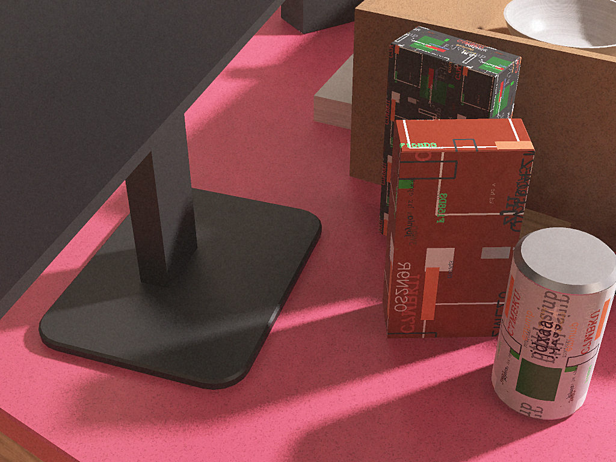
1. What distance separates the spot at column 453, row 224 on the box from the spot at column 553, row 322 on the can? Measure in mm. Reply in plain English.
About 98mm.
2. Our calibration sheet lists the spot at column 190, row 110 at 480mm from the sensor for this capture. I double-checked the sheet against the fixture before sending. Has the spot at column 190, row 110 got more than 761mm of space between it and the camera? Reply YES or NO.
NO
